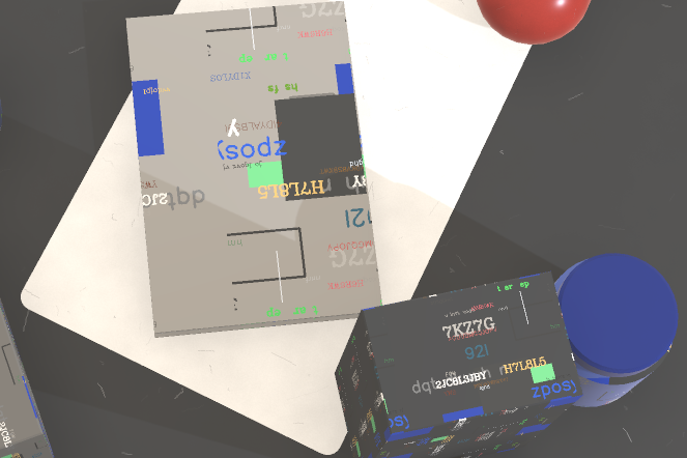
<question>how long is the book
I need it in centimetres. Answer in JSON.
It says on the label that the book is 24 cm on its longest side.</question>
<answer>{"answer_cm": 24}</answer>
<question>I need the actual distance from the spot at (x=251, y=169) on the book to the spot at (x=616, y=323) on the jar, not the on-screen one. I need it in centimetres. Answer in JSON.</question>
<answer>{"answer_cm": 29.2}</answer>
